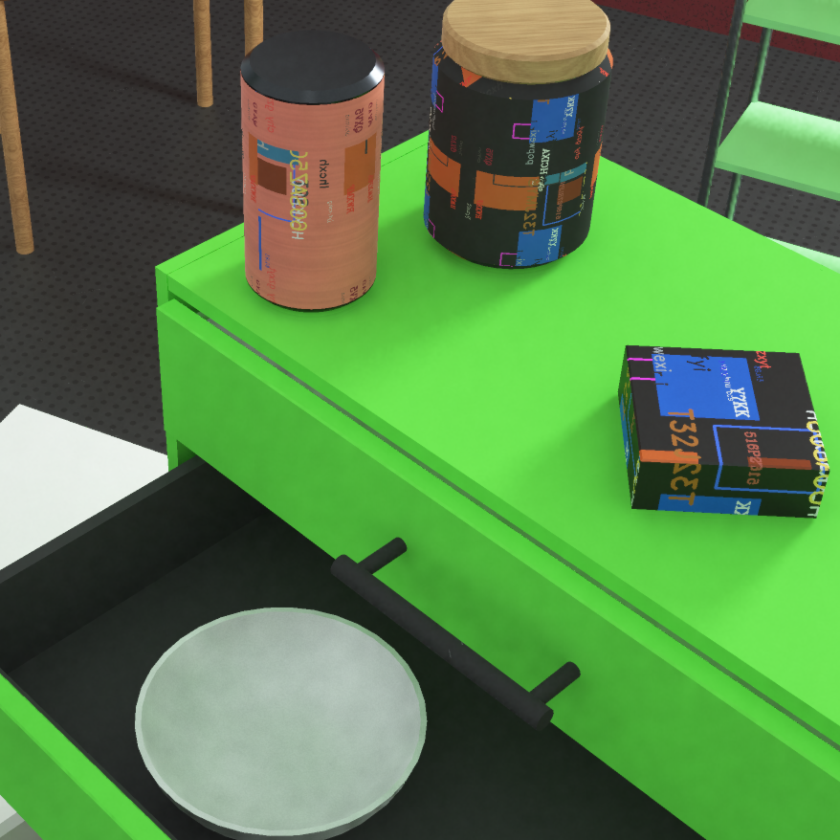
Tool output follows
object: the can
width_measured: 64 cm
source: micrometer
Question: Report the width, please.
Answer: About 64 millimetres, going by the photo. Is 64 cm a typo?

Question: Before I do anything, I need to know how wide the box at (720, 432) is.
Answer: 82 millimetres

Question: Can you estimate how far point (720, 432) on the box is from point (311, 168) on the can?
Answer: 218 millimetres

